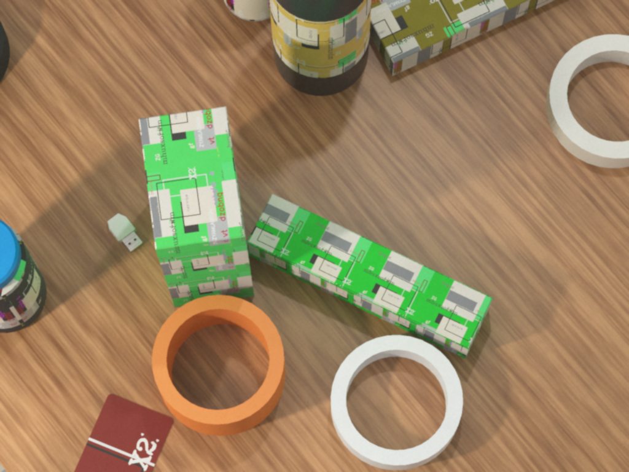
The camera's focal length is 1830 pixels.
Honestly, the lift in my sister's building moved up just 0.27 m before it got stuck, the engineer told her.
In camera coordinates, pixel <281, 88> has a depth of 1.46 m.
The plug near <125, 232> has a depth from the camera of 1.42 m.
